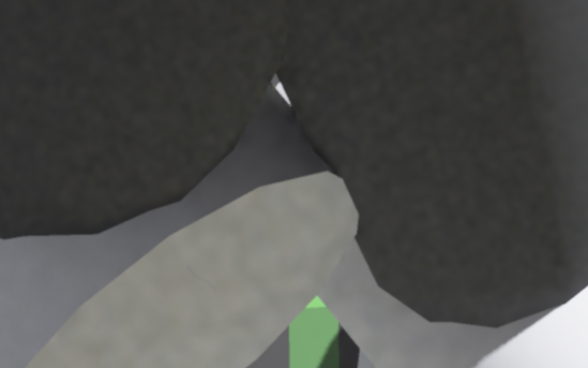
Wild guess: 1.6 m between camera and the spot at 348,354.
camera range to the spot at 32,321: 0.38 m
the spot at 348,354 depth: 0.67 m
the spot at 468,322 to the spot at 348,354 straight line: 0.21 m
